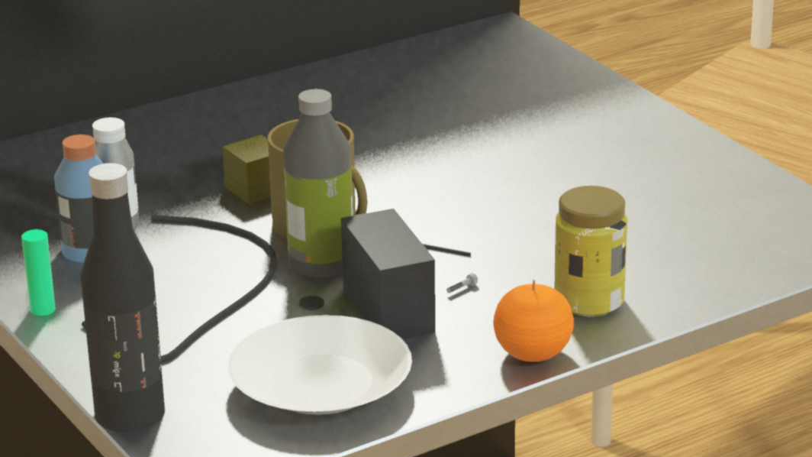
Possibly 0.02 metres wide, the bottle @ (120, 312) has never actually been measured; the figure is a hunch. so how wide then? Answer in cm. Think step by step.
Depth ~ 183.7 cm
Opposite edges: (82, 300), (155, 294)
Span in pixels = sqrt((155 - 82)**2 + (300 - 294)**2) = 73 px
Focal length ~ 2230 px
Actual span = depth * span in pixels / focal length = 183.7 * 73 / 2230 = 6.0 cm
